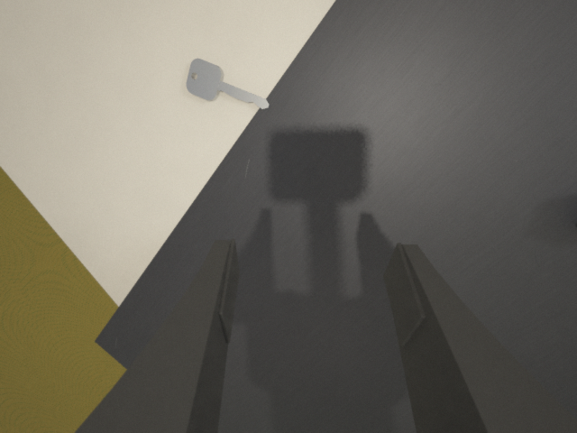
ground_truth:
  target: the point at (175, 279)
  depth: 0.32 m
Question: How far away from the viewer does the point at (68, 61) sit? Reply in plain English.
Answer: It's 0.282 m away.

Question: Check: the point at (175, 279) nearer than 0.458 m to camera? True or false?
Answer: true

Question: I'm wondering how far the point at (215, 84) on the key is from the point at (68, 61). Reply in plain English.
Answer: I get 0.15 m.

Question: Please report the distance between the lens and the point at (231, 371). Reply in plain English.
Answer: The camera is 0.337 m from the point at (231, 371).

